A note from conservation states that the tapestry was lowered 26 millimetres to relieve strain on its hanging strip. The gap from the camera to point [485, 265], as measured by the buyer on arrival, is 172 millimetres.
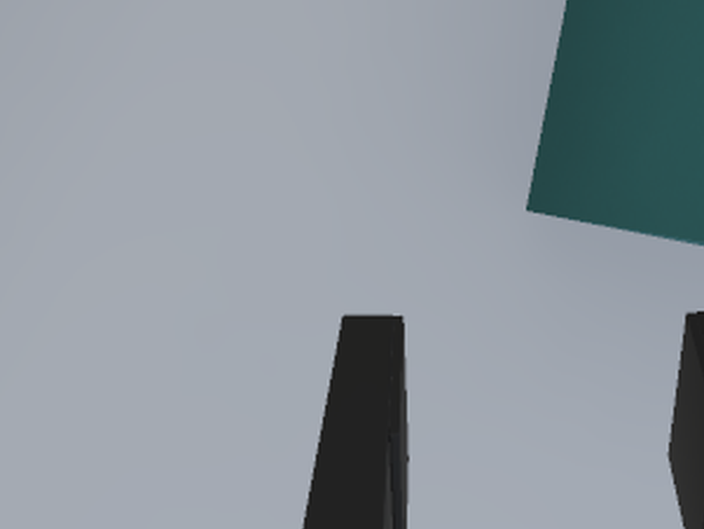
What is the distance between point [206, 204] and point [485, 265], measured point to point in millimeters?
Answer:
~41 millimeters
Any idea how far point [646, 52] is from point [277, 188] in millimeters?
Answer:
~52 millimeters
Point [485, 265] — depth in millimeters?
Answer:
172 millimeters
